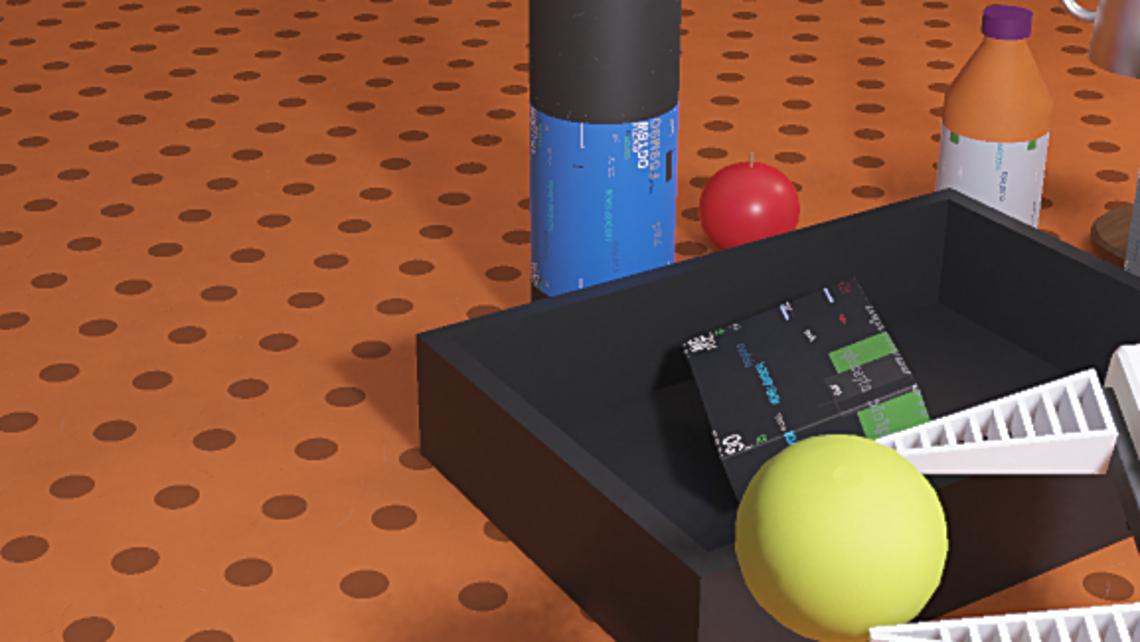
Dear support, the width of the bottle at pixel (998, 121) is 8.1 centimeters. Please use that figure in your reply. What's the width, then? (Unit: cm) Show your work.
Actual size = 8.1 cm (your figure)
There's nothing to calculate: the width is 8.1 cm.
